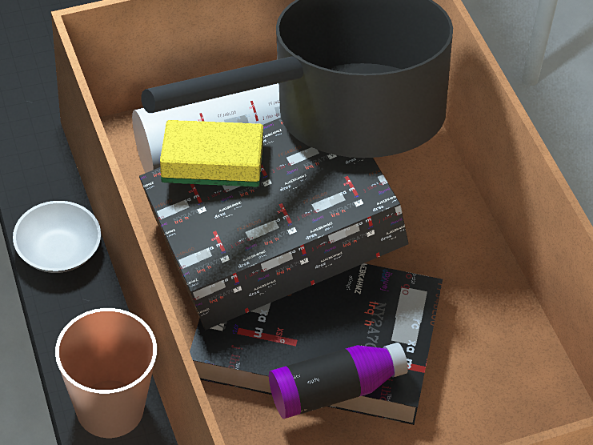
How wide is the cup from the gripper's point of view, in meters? 0.09
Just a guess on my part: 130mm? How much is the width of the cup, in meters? 0.09
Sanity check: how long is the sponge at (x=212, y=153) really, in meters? 0.1
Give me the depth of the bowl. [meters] 1.74
